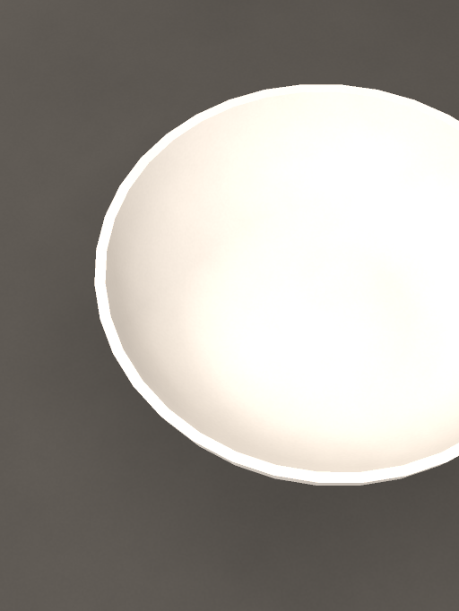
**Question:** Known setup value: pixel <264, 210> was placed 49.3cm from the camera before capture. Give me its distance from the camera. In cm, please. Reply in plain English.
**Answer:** Based on your figure, 49.3cm.

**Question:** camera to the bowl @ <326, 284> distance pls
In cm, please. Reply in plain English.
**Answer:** 48.3cm.

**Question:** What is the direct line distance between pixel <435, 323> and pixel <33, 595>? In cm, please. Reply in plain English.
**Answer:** It comes to 15.4cm.

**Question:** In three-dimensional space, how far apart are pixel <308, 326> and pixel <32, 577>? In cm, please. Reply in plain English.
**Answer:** Straight line: 11.9cm.

